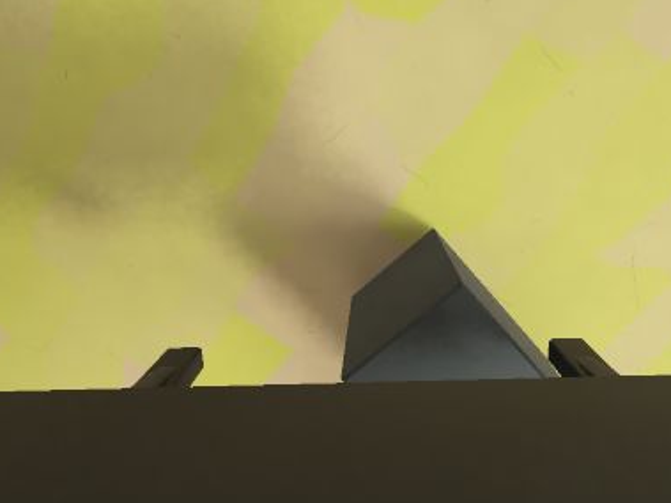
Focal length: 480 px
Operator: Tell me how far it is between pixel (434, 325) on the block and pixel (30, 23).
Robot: about 19.5 cm
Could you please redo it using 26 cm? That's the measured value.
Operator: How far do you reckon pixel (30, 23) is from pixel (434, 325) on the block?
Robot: 26 cm
